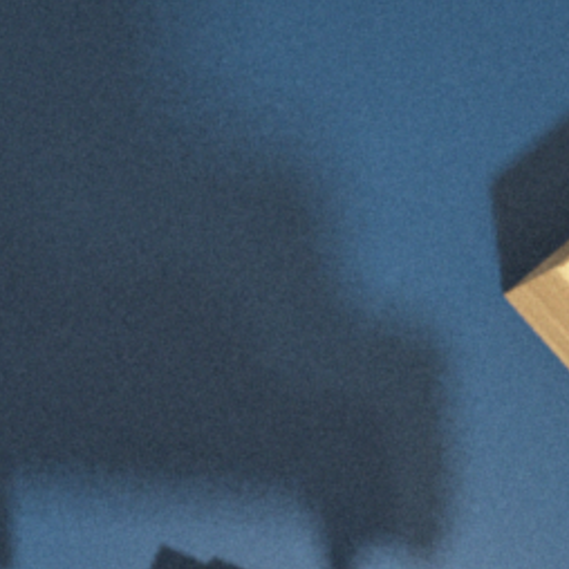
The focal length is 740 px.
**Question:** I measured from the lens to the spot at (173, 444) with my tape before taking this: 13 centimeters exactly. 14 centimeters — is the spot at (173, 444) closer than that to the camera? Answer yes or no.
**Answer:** Yes

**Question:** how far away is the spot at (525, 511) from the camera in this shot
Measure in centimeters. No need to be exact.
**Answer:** Seen from the camera, the spot at (525, 511) lies at a depth of 13 centimeters.

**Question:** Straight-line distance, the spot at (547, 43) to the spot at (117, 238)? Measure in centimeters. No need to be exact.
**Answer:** Taking depth into account, the spot at (547, 43) and the spot at (117, 238) are 9 centimeters apart.

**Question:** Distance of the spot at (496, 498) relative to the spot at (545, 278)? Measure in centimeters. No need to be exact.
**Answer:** The vector from the spot at (545, 278) to the spot at (496, 498) has a length of 4 centimeters.

